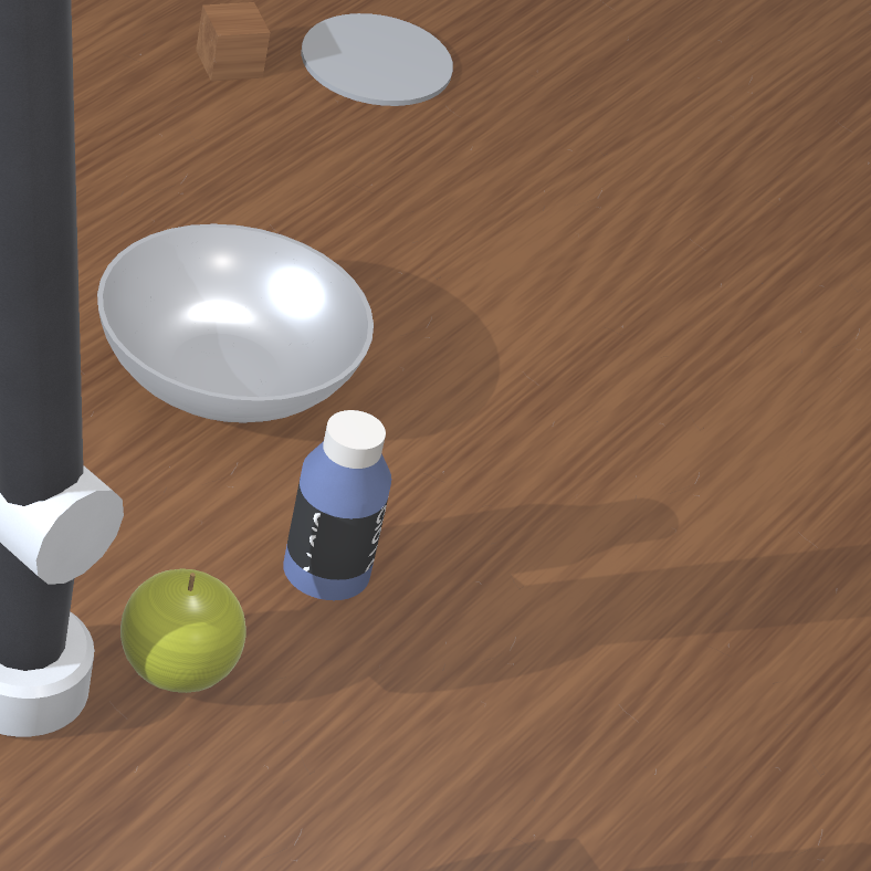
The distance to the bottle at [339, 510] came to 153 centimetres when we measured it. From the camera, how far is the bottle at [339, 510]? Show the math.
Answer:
Distance ≈ 153.0 cm (from the question)
There's nothing to calculate: the depth is 153.0 cm.
